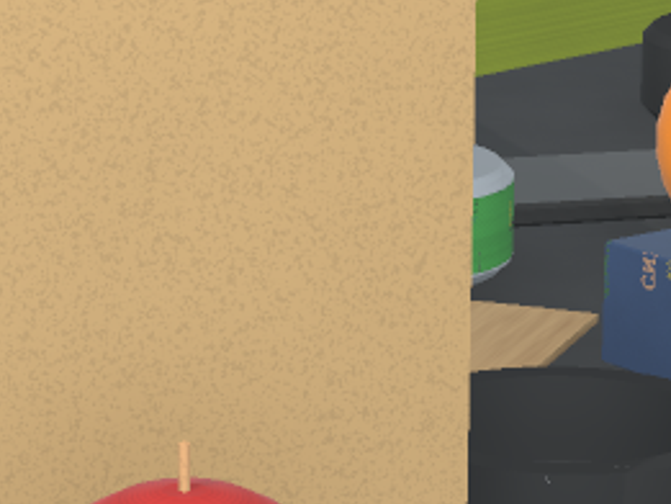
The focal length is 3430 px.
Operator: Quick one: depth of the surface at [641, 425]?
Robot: 92.1 cm
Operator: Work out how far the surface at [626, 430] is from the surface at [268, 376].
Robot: 19.3 cm
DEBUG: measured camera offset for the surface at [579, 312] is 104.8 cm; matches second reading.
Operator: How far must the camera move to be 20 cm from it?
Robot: 84.8 cm
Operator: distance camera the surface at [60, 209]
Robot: 71.3 cm
